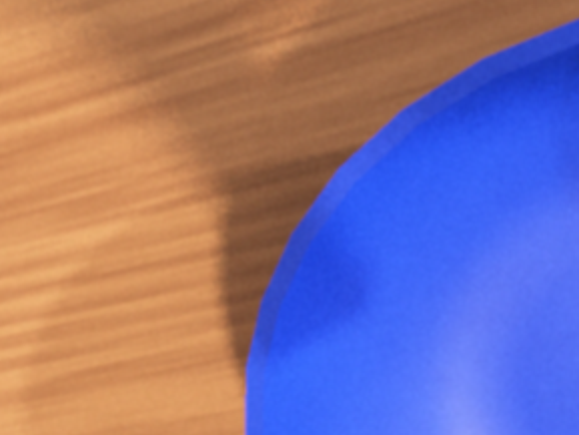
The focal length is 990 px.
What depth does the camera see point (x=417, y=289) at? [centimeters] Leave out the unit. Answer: 17
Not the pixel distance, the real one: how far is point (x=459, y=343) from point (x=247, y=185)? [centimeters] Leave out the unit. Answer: 4.8
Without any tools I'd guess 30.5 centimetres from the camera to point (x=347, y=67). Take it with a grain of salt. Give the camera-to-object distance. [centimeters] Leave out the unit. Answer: 16.8
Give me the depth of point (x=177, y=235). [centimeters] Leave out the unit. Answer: 19.1
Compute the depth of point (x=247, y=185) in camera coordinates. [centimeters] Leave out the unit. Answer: 18.3
